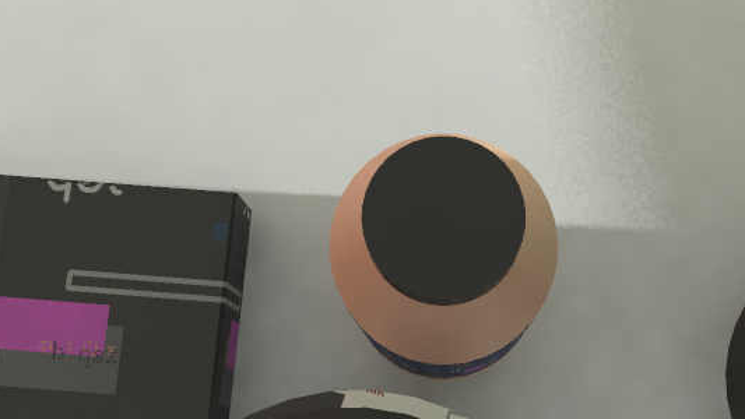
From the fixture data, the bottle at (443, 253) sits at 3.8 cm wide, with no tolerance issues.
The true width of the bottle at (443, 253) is 3.8 cm.
